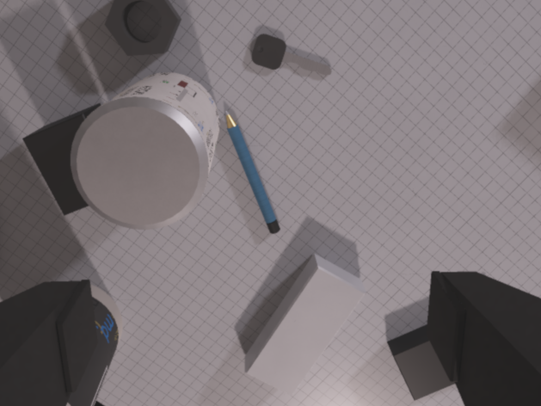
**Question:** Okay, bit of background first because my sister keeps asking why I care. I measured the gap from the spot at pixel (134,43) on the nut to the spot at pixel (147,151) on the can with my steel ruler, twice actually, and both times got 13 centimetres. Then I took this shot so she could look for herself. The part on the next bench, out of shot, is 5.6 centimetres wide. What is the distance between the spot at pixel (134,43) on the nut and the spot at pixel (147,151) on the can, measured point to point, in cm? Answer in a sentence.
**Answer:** Measured in 3D, the distance from the spot at pixel (134,43) on the nut to the spot at pixel (147,151) on the can is 13 centimetres.

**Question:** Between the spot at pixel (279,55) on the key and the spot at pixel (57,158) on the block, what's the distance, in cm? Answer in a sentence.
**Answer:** Between the spot at pixel (279,55) on the key and the spot at pixel (57,158) on the block, the distance is 17.7 centimetres.

